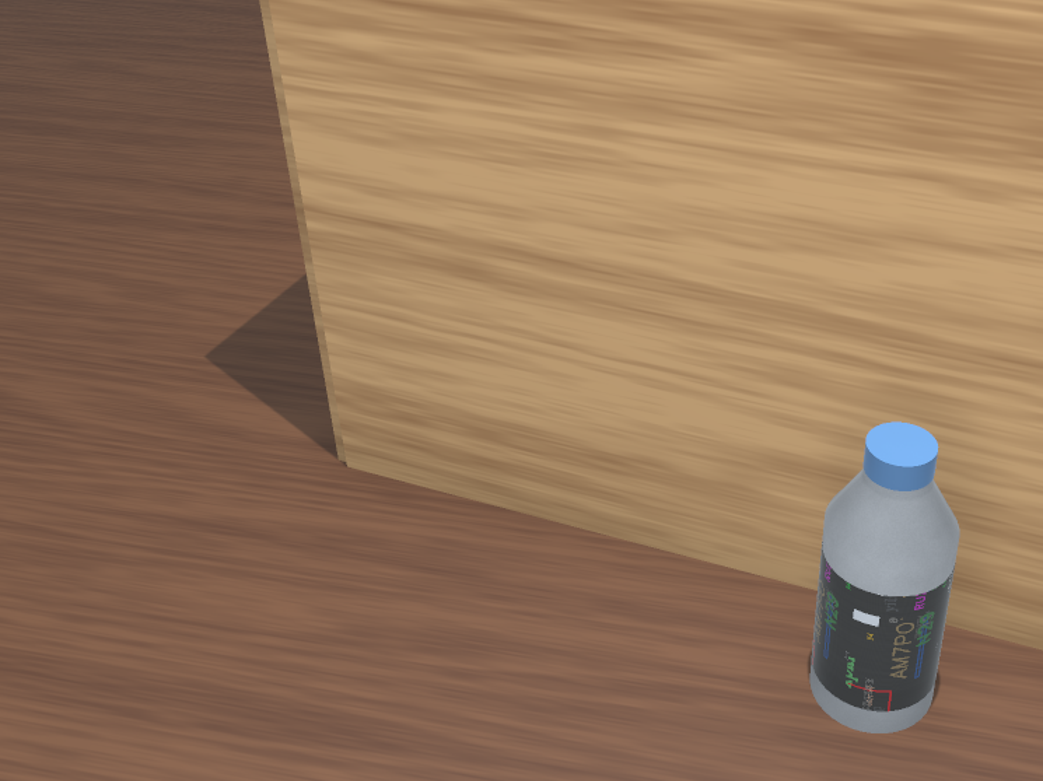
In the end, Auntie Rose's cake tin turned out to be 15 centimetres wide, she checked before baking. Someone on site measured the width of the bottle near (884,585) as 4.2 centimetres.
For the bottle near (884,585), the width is 4.2 centimetres.
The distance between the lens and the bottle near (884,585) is 39.1 centimetres.
